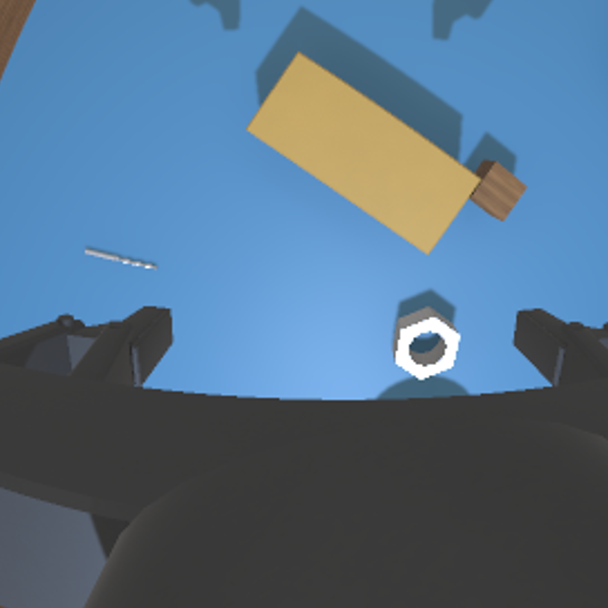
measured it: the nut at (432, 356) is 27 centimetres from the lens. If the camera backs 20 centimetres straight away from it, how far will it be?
47 centimetres

